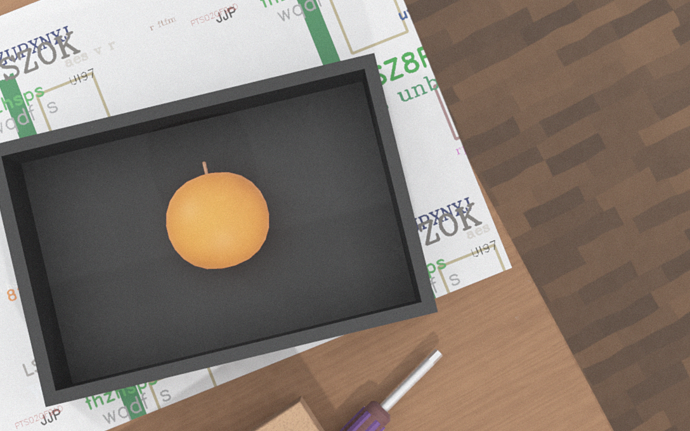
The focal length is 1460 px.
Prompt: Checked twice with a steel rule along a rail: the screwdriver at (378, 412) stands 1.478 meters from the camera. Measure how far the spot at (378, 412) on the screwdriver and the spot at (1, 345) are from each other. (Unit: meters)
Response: roughly 0.394 meters

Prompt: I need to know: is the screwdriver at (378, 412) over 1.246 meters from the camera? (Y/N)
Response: Y

